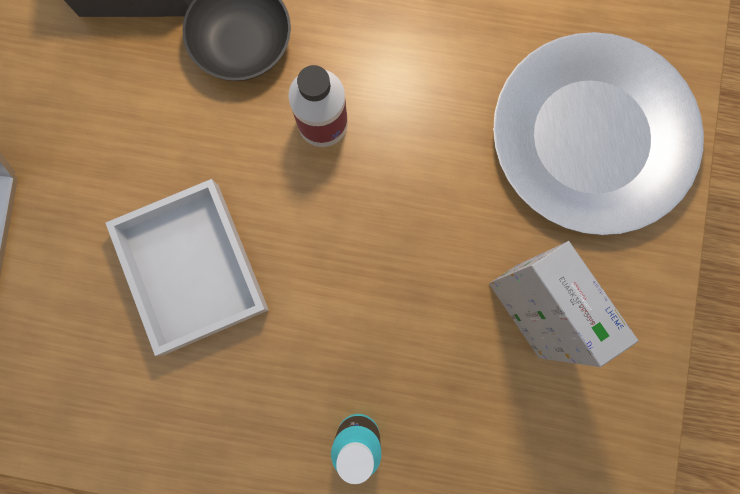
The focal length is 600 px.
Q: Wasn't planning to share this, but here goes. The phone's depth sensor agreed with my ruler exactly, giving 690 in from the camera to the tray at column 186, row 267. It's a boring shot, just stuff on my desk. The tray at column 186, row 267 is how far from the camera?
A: Roughly 25.1 in. The 690 in figure must have the wrong number or unit.
